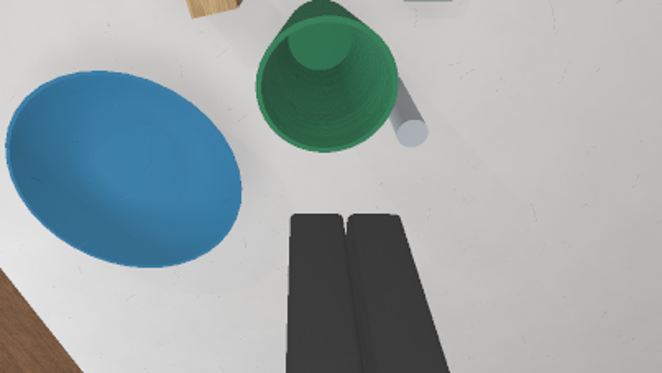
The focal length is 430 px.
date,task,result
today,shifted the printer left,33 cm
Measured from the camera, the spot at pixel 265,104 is 23.6 cm away.
